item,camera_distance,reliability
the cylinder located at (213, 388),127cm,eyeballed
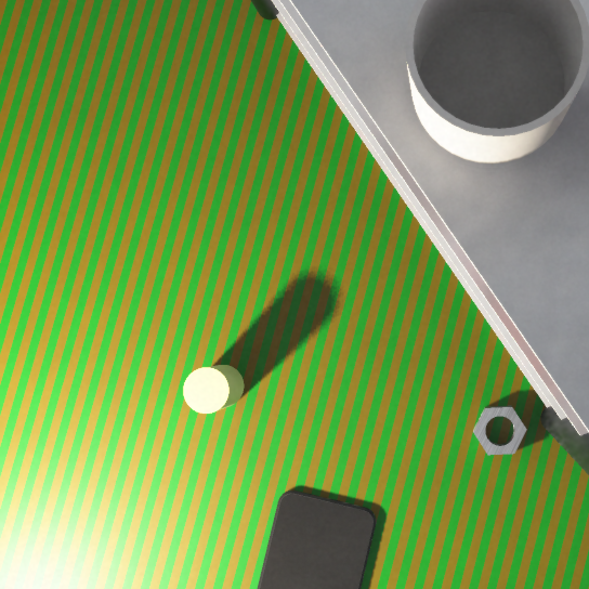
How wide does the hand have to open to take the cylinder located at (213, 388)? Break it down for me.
Depth ≈ 96.3 cm
Opposite edges: (206, 367), (220, 408)
Size in the image = √((220 − 206)² + (408 − 367)²) = 43 px
Focal length ≈ 1460 px
Physical size = depth × size in the image / focal length = 96.3 × 43 / 1460 = 2.8 cm
